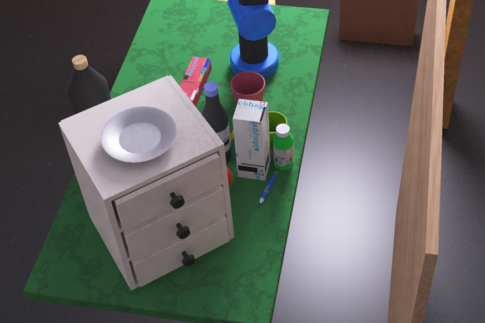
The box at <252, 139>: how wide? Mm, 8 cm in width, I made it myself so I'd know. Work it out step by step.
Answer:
Actual span ≈ 8.0 cm (given)
Answer: 8.0 cm
